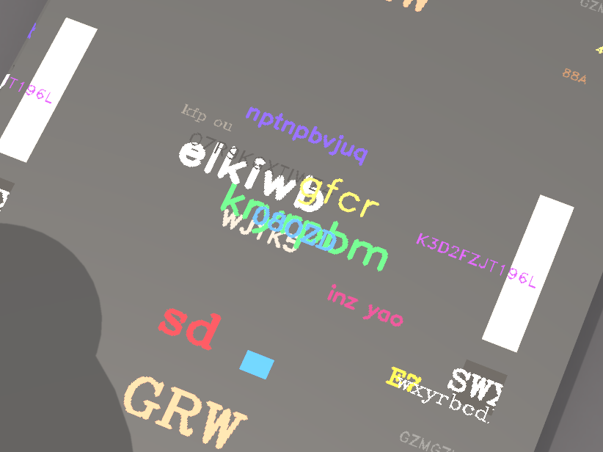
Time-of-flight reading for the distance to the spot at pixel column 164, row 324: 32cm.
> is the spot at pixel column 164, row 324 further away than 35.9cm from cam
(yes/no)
no
